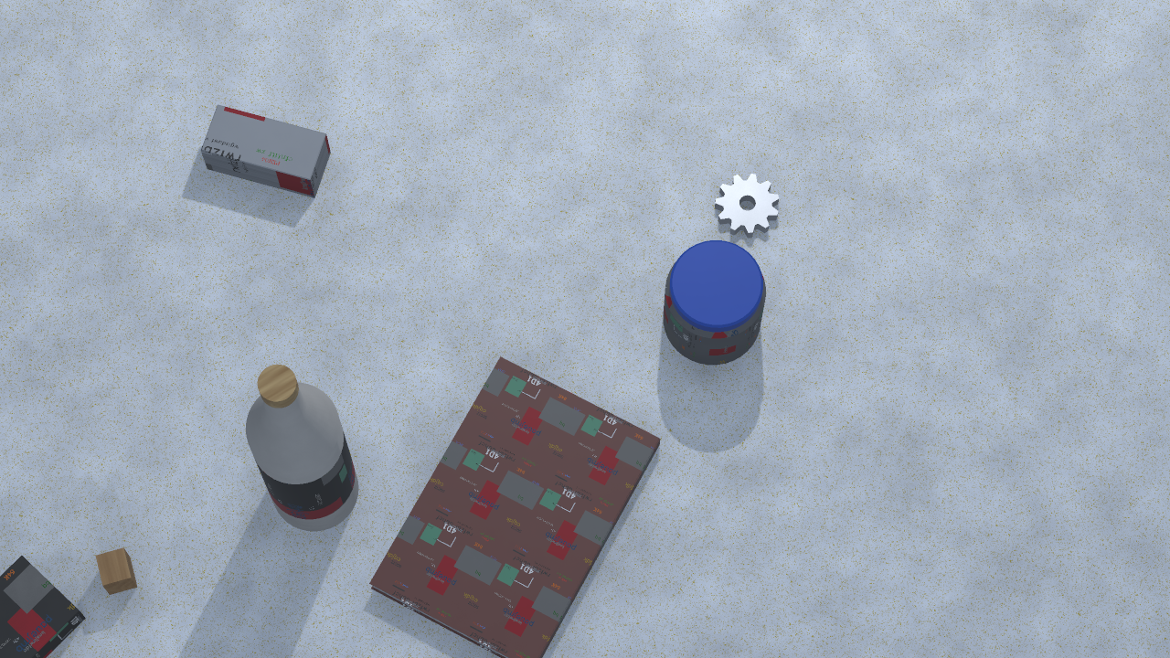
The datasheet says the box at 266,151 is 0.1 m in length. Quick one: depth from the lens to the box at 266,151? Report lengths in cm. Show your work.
Actual size ~ 10.0 cm (from the question)
Edge pixels: (207, 135), (325, 167)
Apparent size = sqrt((325 - 207)**2 + (167 - 135)**2) = 122 px
Focal length ~ 2660 px
Distance = focal length * actual size / apparent size = 2660 * 10.0 / 122 = 218.0 cm
